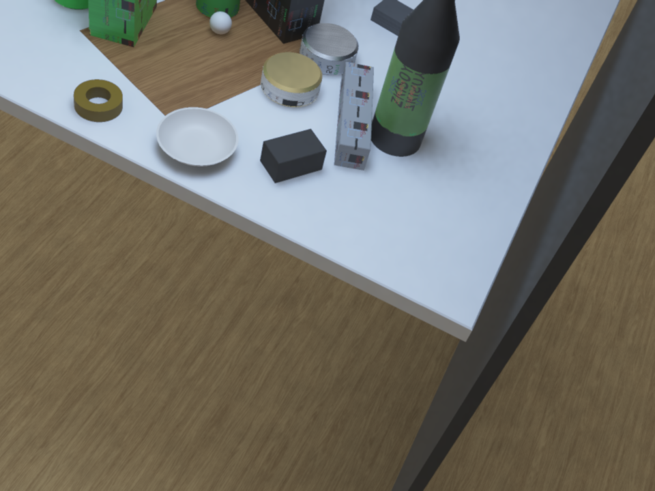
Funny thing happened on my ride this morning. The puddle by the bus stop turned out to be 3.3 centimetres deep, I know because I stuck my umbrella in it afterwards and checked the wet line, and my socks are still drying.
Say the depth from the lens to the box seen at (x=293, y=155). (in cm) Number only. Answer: 112
